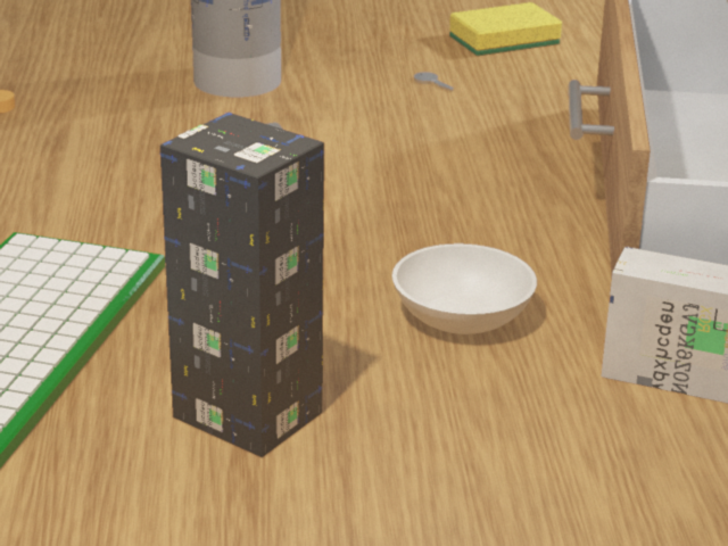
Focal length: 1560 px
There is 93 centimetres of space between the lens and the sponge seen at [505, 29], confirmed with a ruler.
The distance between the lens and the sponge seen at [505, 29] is 93 centimetres.
